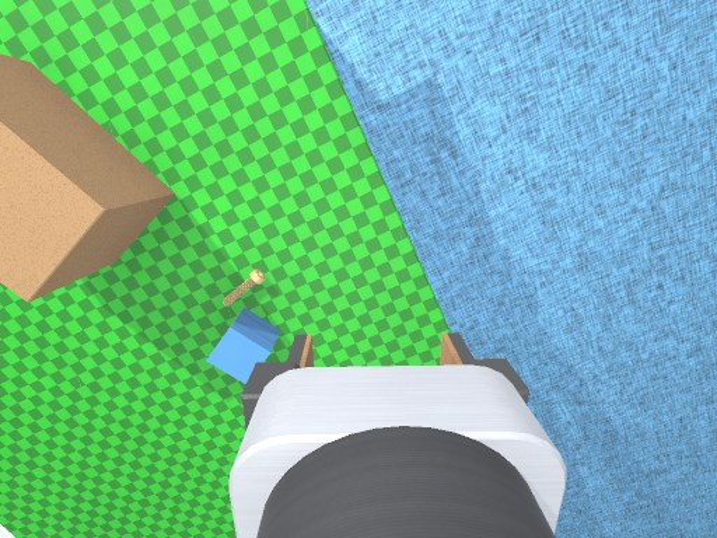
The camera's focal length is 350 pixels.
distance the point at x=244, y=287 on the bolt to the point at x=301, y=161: 116 mm.
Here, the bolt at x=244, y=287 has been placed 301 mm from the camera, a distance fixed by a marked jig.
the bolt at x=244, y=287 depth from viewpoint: 301 mm.
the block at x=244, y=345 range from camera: 286 mm.
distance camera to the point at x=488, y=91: 858 mm.
